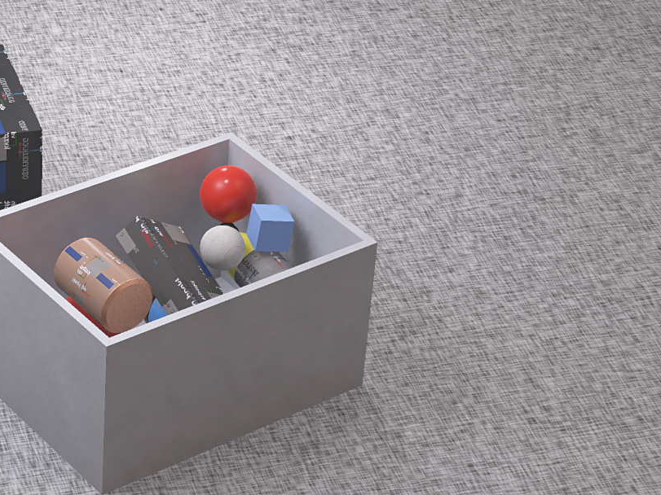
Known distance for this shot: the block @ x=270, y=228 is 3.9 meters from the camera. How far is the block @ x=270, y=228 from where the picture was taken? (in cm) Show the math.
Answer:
Distance = 390.0 cm (given)
There's nothing to calculate: the depth is 390.0 cm.
